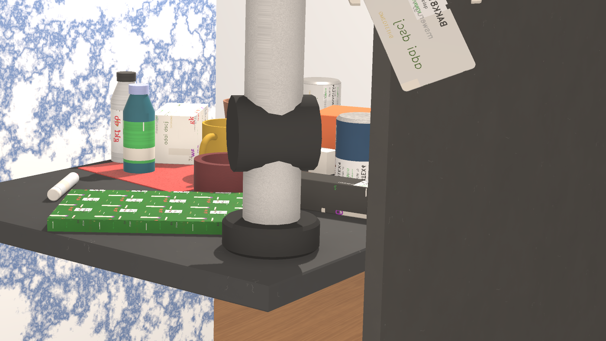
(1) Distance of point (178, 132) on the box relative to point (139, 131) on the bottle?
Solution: 9.1 cm
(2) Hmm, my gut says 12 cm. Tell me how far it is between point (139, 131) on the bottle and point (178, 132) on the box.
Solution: 9.1 cm
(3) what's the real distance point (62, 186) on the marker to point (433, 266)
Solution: 60 cm
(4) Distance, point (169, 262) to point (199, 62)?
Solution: 121.8 cm
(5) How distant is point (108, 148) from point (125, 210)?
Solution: 84.4 cm
